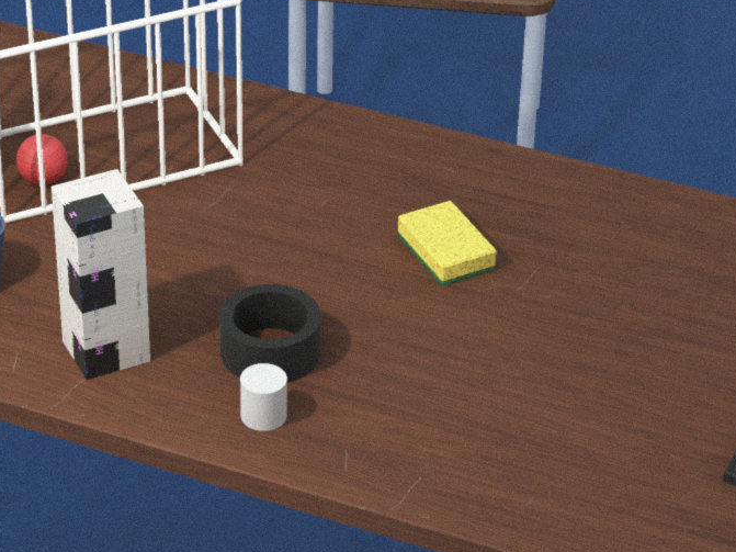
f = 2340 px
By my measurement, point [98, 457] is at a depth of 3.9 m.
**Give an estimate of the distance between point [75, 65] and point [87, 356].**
I get 0.37 m.

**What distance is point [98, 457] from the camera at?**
3.9 m.

